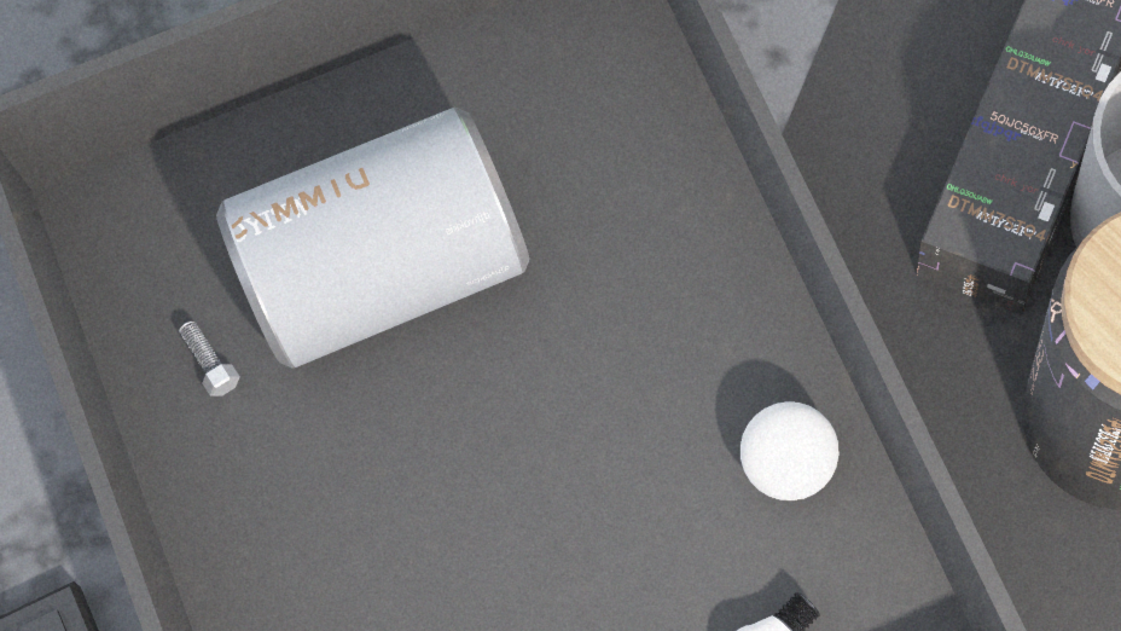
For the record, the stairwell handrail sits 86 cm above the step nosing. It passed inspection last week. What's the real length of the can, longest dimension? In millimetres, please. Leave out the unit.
109
